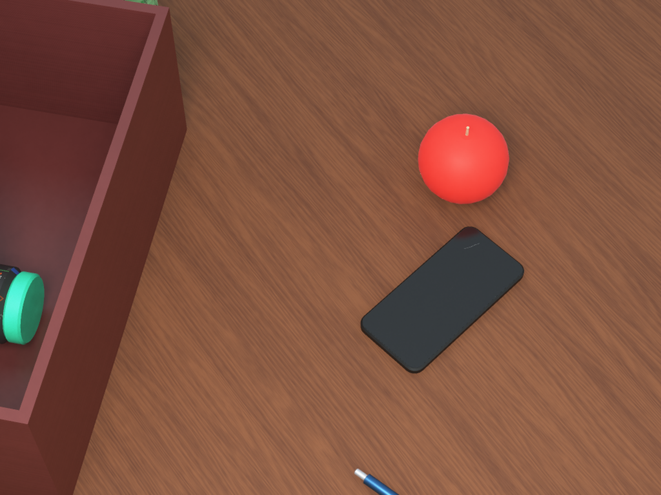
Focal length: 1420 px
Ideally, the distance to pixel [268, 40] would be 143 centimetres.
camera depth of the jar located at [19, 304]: 114 centimetres.
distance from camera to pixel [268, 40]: 137 centimetres.
